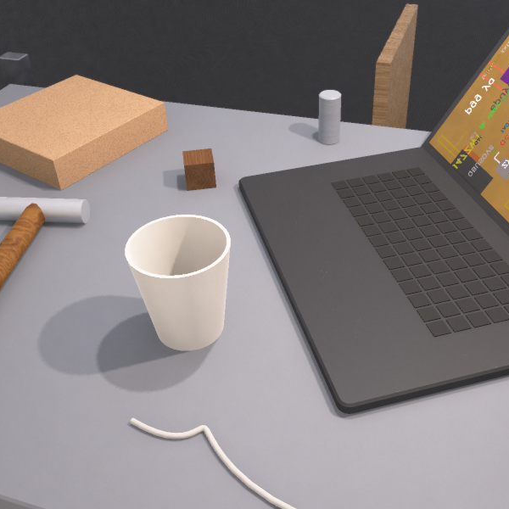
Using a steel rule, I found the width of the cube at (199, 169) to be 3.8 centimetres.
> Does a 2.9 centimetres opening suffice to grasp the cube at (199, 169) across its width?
nope
